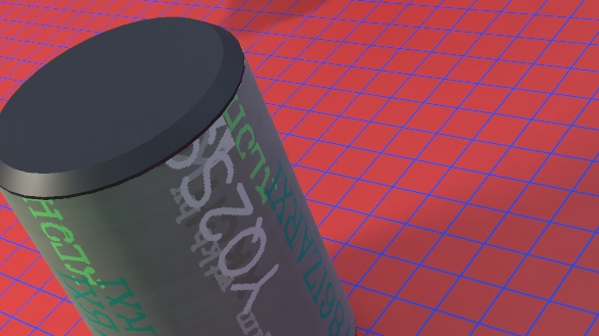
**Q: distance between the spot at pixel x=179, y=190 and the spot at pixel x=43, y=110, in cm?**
Approximately 5 cm

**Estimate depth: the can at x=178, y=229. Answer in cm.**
Approximately 26.3 cm

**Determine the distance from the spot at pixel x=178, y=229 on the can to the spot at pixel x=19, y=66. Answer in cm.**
Approximately 32.9 cm

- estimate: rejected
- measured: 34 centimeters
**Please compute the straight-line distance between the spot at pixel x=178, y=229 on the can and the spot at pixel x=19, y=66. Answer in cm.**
34 cm

